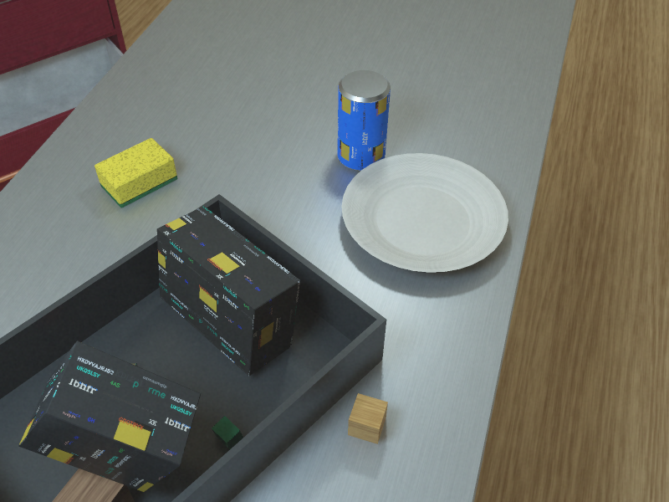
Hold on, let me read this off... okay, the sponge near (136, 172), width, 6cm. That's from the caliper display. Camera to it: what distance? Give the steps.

Physical span = 6.0 cm (your figure)
Endpoints: (126, 150), (147, 193)
Apparent span = √((147 − 126)² + (193 − 150)²) = 48 px
Focal length ≈ 730 px
Depth = focal length × physical span ÷ apparent span = 730 × 6.0 ÷ 48 = 91.2 cm
